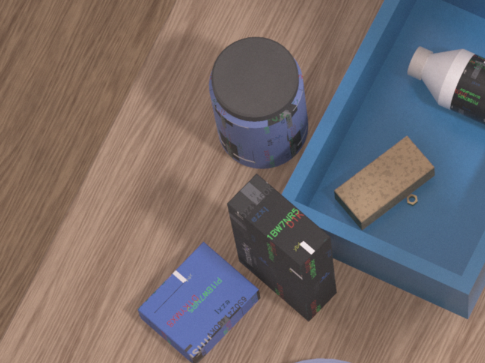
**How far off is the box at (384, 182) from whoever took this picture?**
8.9ft

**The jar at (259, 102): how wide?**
0.3ft

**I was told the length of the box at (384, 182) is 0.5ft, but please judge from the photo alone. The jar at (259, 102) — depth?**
8.6ft

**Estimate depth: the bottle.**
8.8ft

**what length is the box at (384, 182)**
0.3ft

